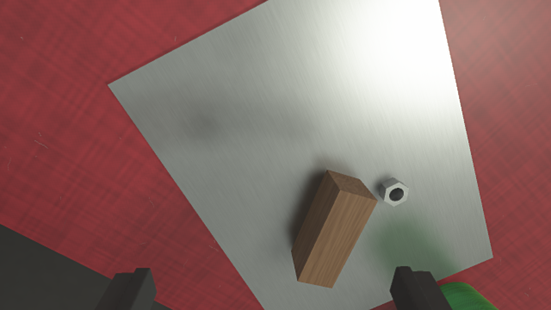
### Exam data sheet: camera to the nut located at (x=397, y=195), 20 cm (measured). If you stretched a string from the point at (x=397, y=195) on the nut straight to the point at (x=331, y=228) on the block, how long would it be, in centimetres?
6 cm.

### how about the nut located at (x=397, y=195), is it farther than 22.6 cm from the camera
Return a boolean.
False

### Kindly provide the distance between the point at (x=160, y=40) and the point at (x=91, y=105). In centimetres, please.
5.5 cm.

